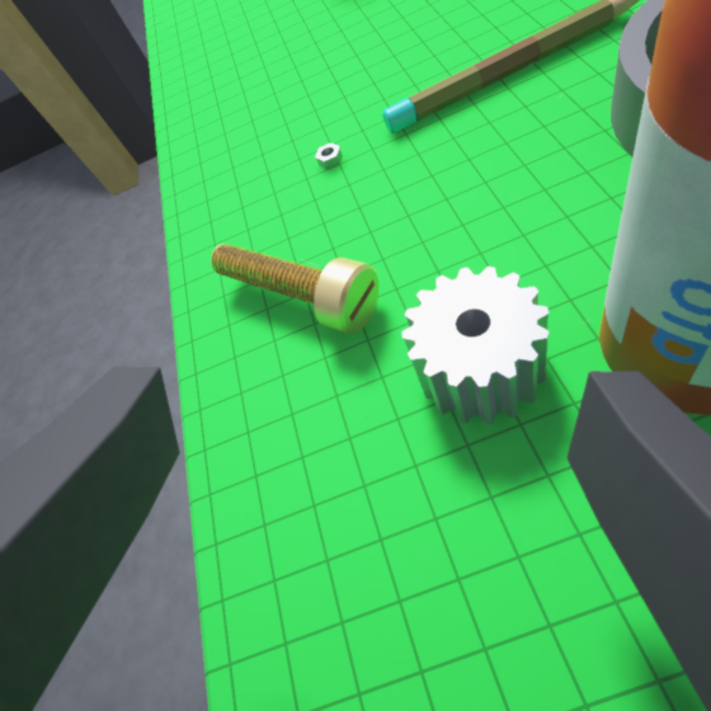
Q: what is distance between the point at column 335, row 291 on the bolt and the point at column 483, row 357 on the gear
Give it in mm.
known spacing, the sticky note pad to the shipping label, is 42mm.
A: Around 51mm
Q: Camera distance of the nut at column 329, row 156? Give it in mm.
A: Around 216mm
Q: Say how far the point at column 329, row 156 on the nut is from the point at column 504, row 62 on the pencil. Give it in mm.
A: Around 81mm
